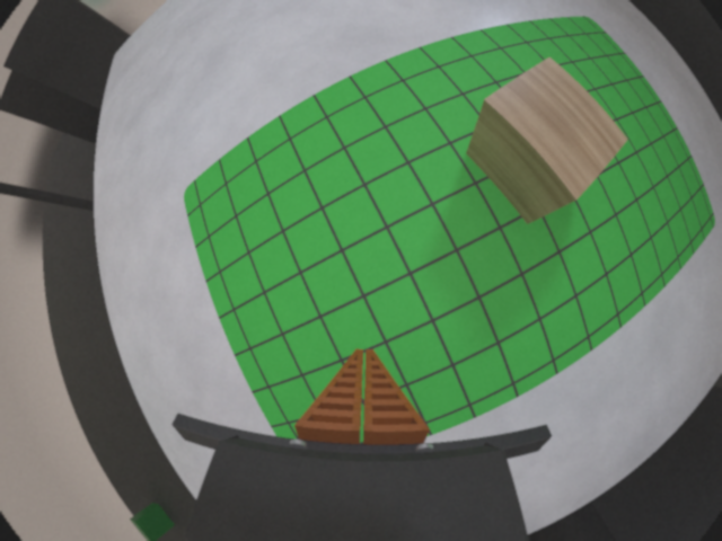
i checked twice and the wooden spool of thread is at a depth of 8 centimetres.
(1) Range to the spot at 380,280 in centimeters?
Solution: 14.6
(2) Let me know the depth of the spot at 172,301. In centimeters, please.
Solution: 18
